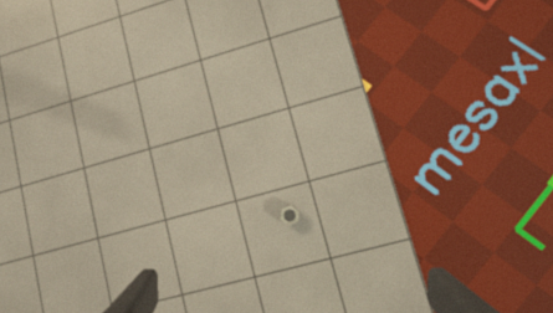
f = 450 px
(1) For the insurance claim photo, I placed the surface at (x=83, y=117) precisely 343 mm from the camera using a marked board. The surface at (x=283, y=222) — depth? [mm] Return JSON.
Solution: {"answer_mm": 317}
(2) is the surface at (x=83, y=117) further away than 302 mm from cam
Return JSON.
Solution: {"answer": true}
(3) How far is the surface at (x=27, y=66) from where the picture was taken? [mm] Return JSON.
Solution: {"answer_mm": 353}
